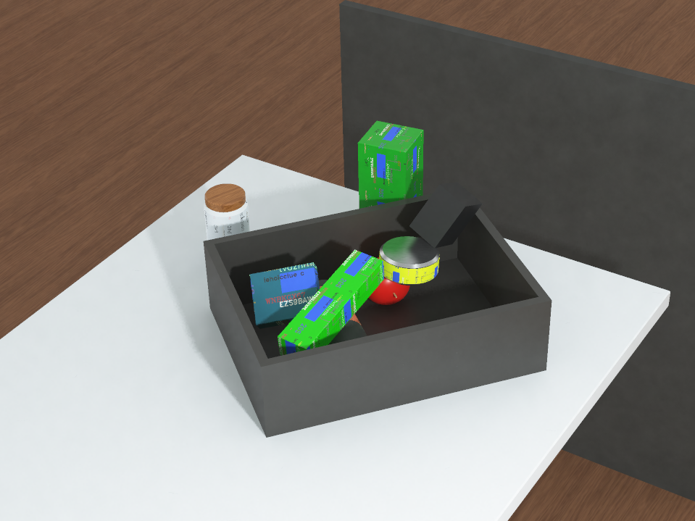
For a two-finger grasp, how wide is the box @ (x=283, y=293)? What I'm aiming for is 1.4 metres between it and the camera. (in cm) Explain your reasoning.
Depth ≈ 192.2 cm
Endpoints: (253, 301), (319, 289)
Apparent size = √((319 - 253)² + (301 - 289)²) = 67 px
Focal length ≈ 1400 px
Real size = depth · apparent size / focal length = 192.2 · 67 / 1400 = 9.2 cm
